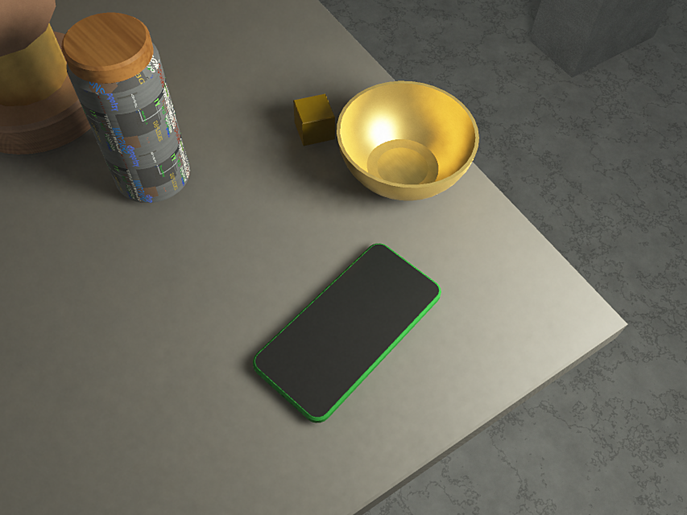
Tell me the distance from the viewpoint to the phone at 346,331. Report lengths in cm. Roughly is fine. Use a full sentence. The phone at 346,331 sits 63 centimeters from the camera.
The depth of the phone at 346,331 is 63 centimeters.

